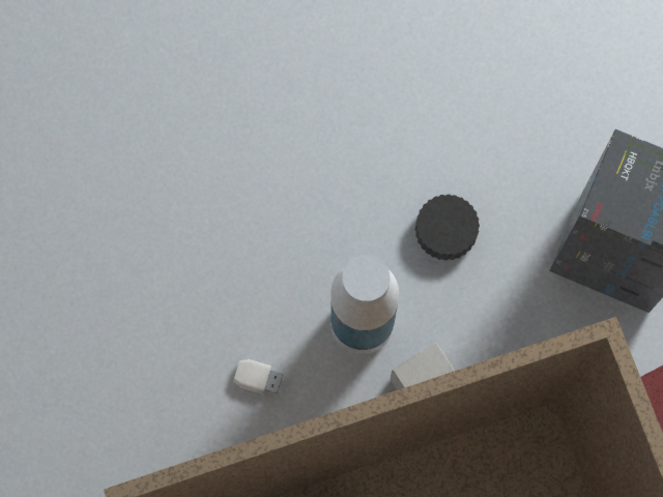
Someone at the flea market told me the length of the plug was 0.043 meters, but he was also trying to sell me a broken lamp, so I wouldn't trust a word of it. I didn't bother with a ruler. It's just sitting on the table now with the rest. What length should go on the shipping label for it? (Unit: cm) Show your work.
Distance from the camera ~ 106.8 cm
Edge pixels: (236, 371), (280, 383)
Apparent span = sqrt((280 - 236)**2 + (383 - 371)**2) = 46 px
Focal length ~ 1530 px
Physical span = distance from the camera * apparent span / focal length = 106.8 * 46 / 1530 = 3.2 cm
